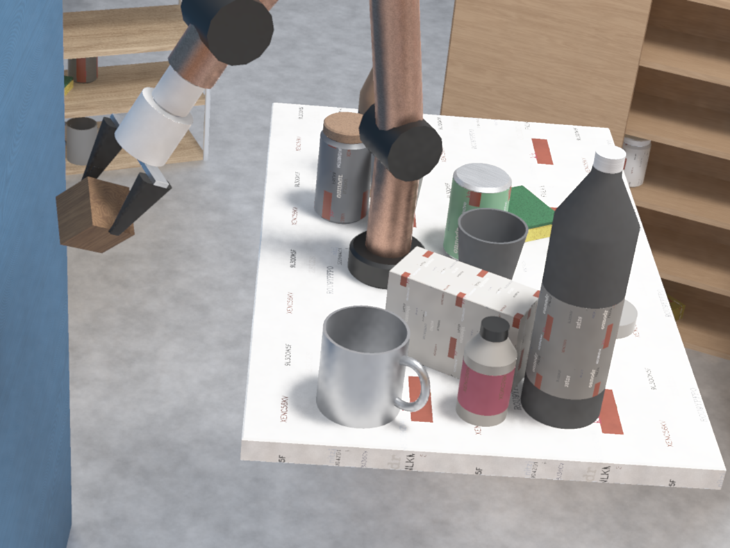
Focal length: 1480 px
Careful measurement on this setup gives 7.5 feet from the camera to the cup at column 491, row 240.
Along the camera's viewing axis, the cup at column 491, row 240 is 7.5 feet out.
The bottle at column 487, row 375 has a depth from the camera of 6.4 feet.
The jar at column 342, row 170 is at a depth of 7.8 feet.
